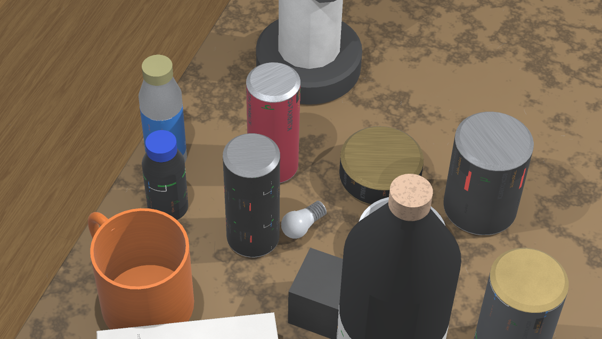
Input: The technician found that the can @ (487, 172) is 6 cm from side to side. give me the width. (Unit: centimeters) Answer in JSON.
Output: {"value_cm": 6}
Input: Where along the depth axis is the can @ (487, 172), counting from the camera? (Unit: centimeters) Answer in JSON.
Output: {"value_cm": 92}
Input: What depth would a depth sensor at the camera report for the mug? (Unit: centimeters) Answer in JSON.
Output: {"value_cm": 96}
